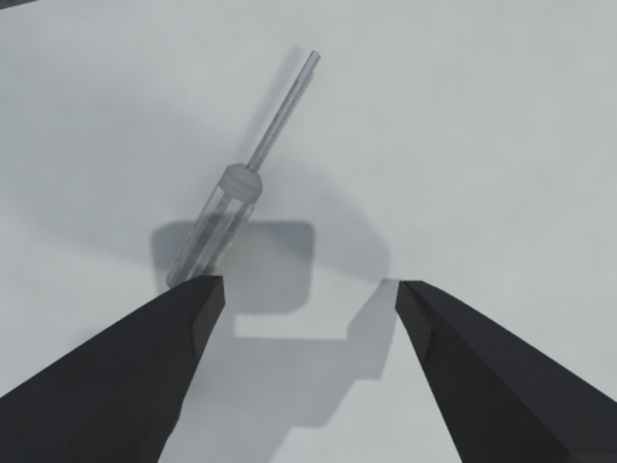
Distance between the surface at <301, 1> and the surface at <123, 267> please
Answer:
12.7 centimetres.
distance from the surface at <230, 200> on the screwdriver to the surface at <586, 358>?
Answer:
19 centimetres.
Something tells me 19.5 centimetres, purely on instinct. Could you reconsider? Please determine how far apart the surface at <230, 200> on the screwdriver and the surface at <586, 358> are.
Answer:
19 centimetres.
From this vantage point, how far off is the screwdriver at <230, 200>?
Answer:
9.1 centimetres.
